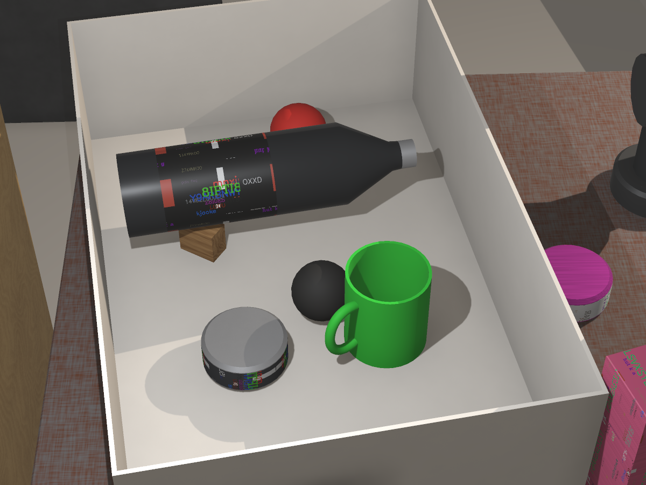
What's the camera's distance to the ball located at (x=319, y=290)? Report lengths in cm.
125 cm, roughly.
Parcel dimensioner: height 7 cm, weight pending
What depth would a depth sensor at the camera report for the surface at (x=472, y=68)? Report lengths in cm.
Approximately 290 cm.
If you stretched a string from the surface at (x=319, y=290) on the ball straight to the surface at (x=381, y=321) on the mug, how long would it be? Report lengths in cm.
I get 8 cm.
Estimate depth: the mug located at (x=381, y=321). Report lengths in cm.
It's 120 cm away.
